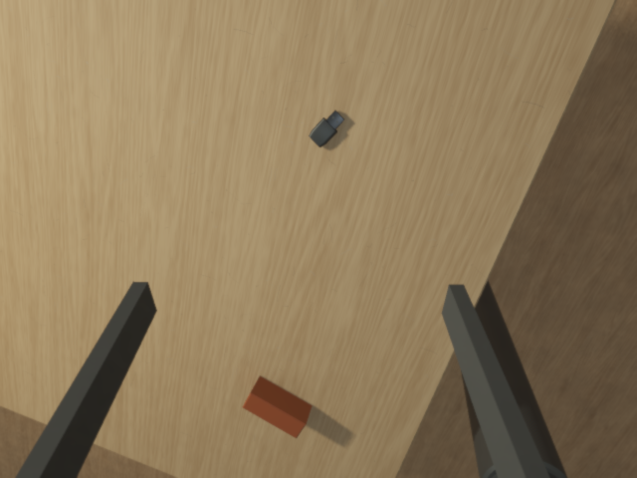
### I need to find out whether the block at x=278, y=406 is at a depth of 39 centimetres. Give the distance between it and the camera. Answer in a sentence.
The depth is 45 centimetres.

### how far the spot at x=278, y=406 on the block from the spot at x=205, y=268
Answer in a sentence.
I get 17.8 centimetres.

